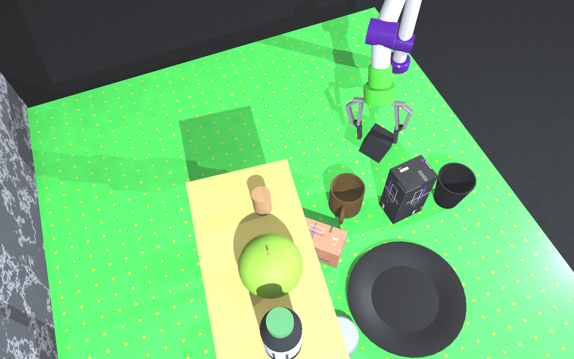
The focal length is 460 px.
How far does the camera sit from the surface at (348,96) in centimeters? 138.3
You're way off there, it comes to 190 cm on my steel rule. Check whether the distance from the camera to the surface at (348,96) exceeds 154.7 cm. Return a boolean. true
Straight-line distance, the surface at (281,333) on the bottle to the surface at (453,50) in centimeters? 305.4
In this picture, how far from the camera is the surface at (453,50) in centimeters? 324.1
